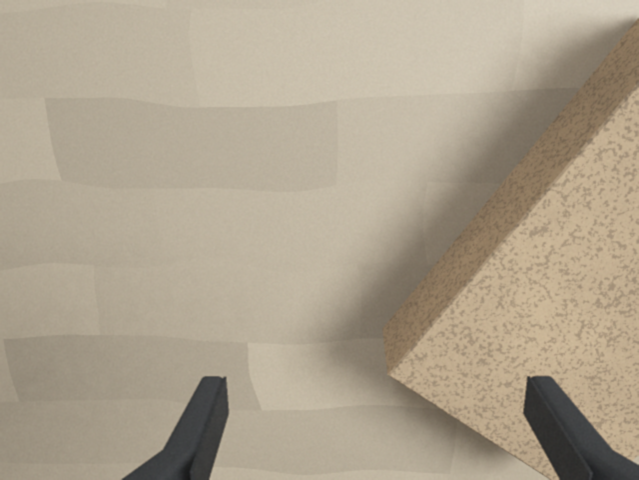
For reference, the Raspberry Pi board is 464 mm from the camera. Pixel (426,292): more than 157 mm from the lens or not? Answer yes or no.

Yes

